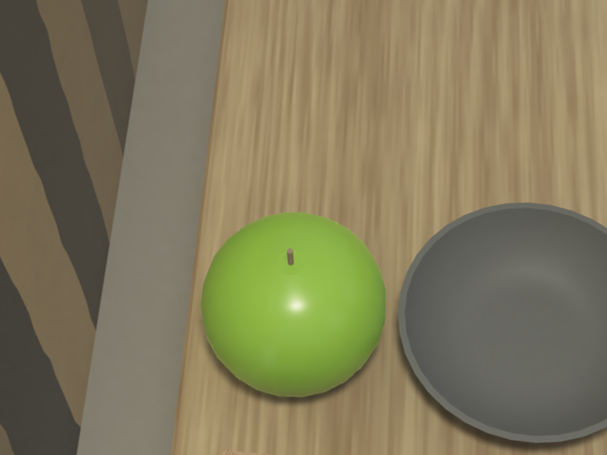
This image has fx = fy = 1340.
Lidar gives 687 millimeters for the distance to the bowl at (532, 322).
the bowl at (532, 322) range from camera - 687 millimeters
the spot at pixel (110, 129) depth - 1590 millimeters
